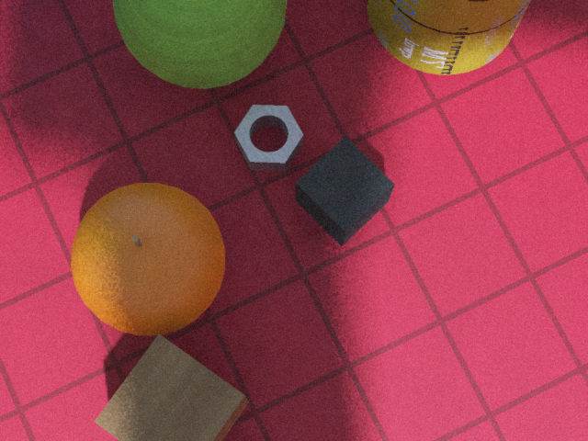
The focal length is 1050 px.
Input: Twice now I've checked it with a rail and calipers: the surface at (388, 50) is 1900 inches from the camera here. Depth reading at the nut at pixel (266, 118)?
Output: ~18 inches
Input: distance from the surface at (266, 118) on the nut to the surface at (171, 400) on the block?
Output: ~5.2 inches
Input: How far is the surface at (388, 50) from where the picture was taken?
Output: It looks closer to 18.4 inches, so I'd double-check that 1900 inches.
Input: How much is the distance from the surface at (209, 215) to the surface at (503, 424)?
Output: ~5.9 inches
